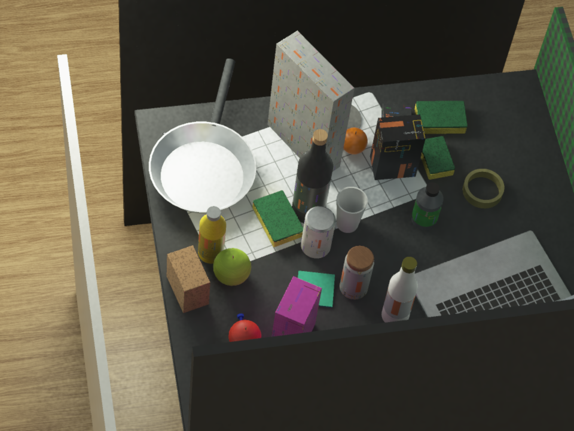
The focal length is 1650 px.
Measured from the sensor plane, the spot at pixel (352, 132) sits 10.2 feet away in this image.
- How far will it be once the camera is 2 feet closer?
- 8.2 feet
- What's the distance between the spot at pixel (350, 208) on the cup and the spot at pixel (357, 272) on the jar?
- 0.6 feet
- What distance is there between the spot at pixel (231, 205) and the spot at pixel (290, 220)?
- 0.4 feet
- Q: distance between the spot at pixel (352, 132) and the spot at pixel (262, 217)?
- 0.8 feet
